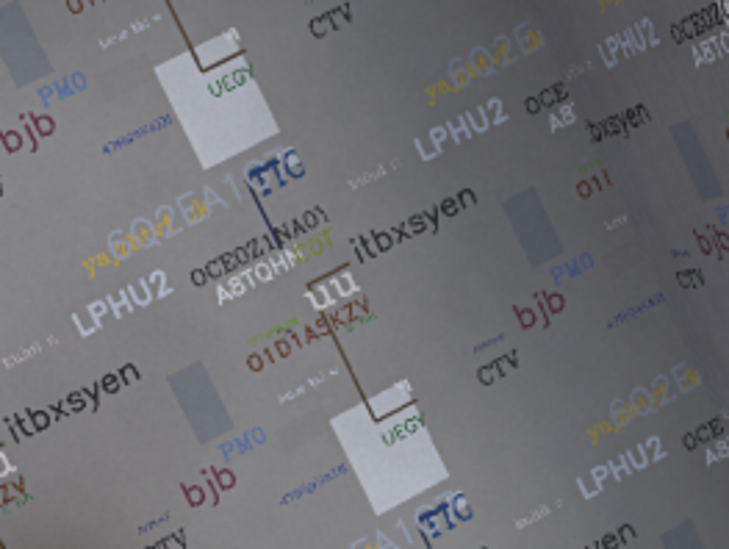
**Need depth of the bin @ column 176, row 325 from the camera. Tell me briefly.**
Somewhere near 9.6 inches.

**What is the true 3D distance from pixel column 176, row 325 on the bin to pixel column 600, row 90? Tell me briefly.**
Around 3.6 inches, point to point.

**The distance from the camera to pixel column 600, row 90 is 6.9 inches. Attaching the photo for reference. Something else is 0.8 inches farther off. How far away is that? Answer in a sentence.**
That comes to 7.7 inches.

